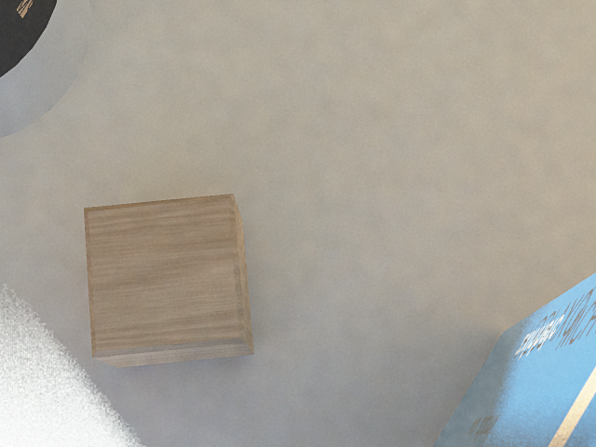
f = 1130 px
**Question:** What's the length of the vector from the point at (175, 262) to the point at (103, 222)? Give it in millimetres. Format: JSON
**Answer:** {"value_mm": 22}

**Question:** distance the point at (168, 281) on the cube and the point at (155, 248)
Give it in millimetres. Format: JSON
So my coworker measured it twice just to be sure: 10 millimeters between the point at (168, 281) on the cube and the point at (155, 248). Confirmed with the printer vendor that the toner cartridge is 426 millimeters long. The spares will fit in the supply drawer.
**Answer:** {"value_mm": 10}

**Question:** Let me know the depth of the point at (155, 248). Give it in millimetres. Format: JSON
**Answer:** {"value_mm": 309}

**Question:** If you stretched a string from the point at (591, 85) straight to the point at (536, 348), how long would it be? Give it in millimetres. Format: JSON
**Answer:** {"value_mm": 142}

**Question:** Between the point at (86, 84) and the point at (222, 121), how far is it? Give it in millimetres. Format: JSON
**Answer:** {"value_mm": 45}

